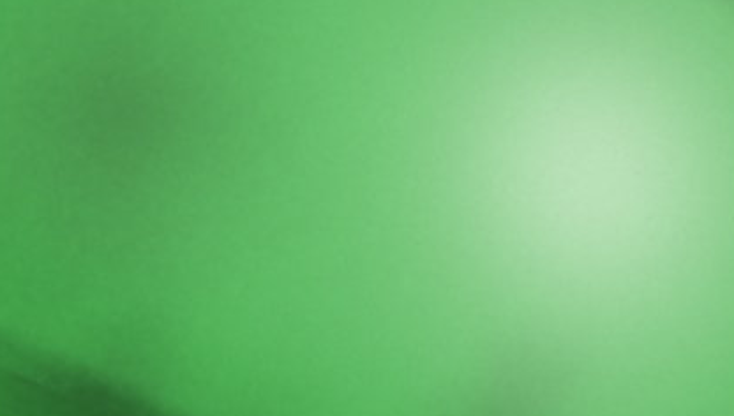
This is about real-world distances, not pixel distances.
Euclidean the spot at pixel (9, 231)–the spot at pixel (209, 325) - 5 centimeters
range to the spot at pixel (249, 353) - 25.4 centimeters
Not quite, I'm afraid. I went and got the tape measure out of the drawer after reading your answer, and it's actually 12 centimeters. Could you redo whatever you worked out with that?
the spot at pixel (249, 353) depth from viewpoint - 12 centimeters
